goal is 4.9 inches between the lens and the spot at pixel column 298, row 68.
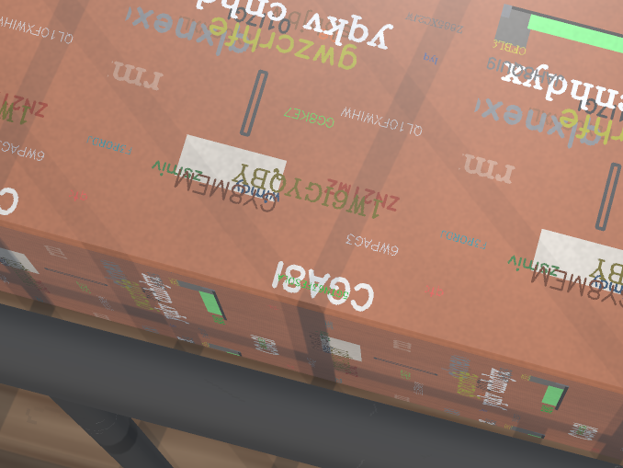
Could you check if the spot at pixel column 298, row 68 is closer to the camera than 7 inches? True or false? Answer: False.
